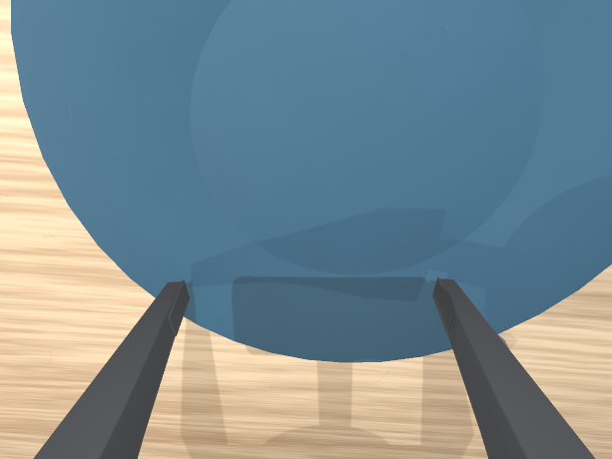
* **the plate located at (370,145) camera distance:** 14 cm
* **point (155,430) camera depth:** 28 cm
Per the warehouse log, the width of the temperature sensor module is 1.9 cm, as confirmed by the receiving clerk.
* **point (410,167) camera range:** 14 cm
